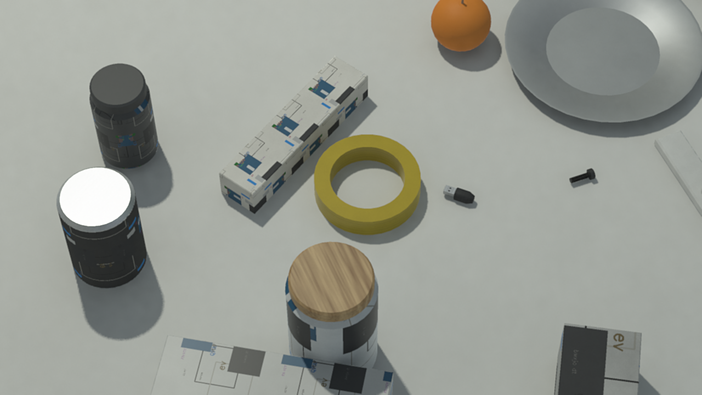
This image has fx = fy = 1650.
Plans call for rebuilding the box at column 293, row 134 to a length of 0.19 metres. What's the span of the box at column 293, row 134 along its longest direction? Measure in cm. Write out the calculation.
Distance from the camera ~ 169.7 cm
Edges: (231, 198), (356, 68)
Size in pixels = sqrt((356 - 231)**2 + (198 - 68)**2) = 180 px
Real size = distance from the camera * size in pixels / focal length = 169.7 * 180 / 1650 = 18.5 cm
